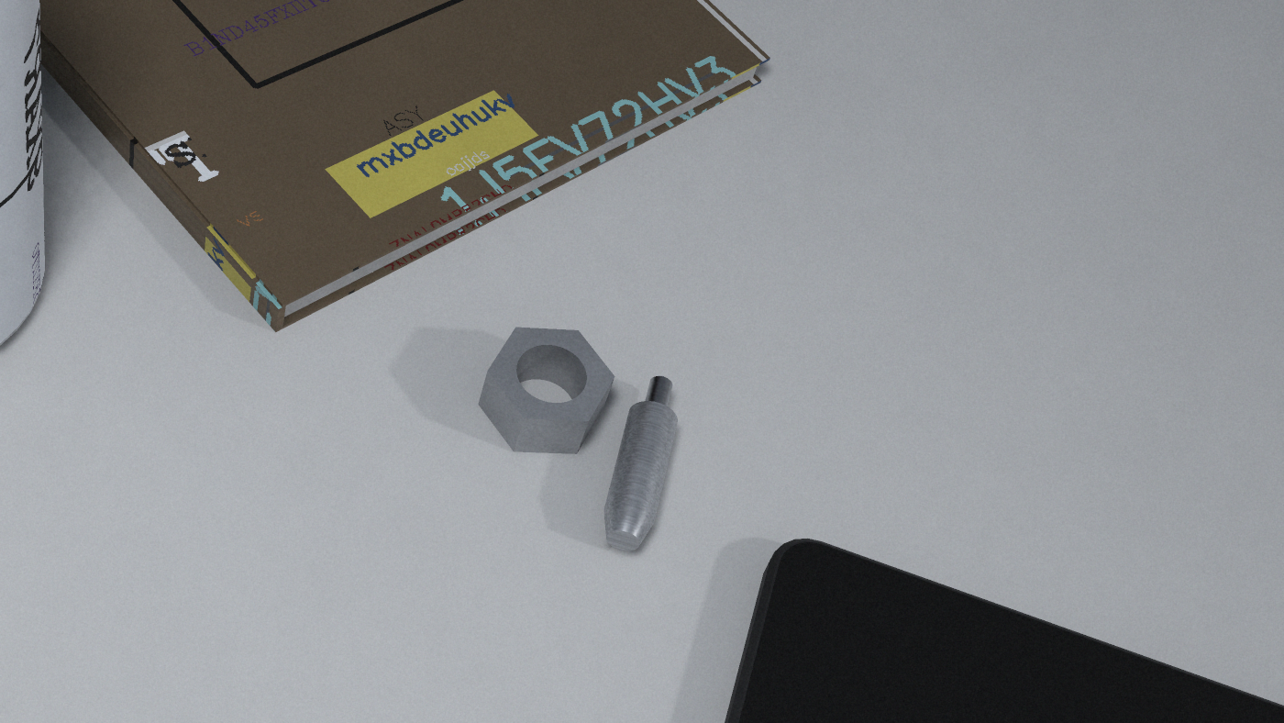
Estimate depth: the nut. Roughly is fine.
0.45 m.
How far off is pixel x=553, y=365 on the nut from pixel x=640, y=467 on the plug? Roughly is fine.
0.04 m.
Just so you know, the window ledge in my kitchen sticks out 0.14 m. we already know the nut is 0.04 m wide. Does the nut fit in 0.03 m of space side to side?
No.
